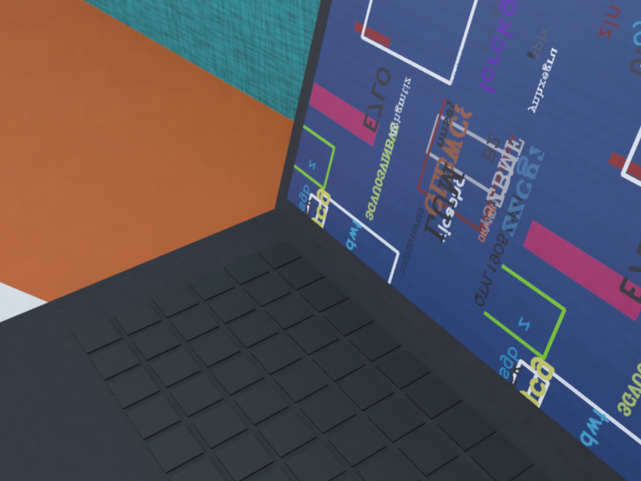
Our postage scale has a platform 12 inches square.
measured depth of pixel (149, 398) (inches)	12.9
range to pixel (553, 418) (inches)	11.8
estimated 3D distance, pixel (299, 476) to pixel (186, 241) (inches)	6.8
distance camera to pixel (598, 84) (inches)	10.7
